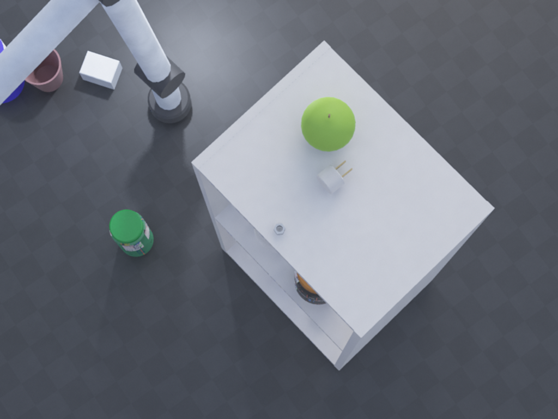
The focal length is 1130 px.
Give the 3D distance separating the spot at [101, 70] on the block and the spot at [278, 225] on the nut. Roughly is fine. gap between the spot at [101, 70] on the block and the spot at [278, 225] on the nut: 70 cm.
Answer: 70 cm
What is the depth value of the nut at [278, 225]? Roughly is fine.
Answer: 122 cm
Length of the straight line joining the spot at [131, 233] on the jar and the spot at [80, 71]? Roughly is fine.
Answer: 31 cm
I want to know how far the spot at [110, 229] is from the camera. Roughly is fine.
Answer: 167 cm
